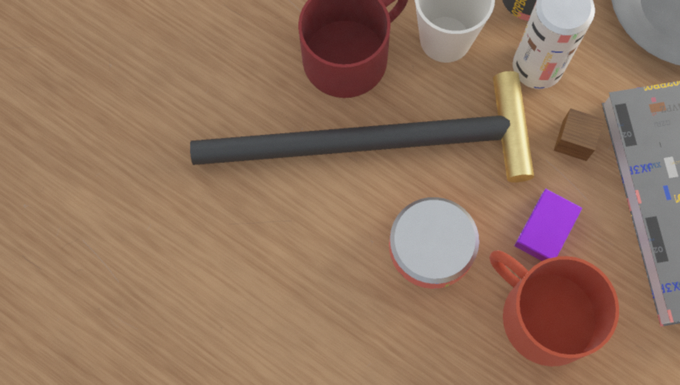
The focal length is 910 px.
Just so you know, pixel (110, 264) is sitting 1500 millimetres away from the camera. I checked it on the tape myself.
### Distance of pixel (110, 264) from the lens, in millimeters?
1500 millimetres.

